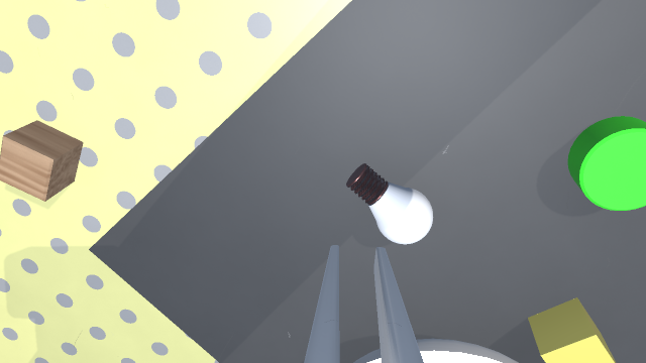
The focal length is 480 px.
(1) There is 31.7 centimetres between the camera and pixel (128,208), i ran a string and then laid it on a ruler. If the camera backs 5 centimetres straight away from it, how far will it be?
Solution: 36.7 centimetres.
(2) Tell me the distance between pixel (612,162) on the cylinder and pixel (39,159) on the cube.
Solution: 30.5 centimetres.
